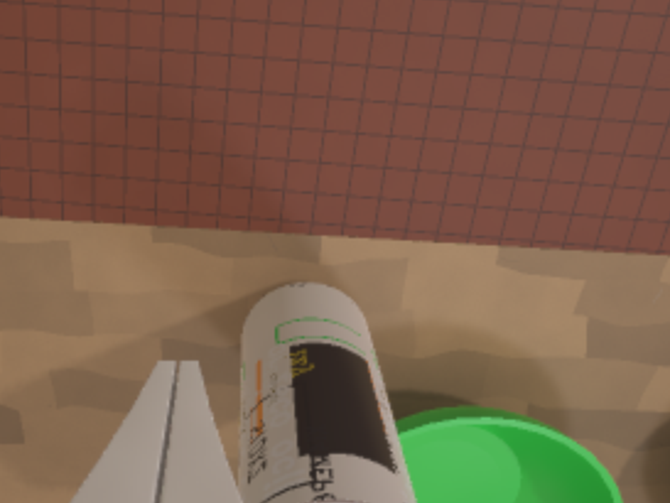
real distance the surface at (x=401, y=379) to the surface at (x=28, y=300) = 6.5 inches.
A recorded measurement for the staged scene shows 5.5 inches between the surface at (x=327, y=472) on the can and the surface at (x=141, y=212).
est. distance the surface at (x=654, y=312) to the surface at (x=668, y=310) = 0.2 inches.
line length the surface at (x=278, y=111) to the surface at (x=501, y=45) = 3.3 inches.
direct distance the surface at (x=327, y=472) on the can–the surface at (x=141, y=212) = 5.5 inches.
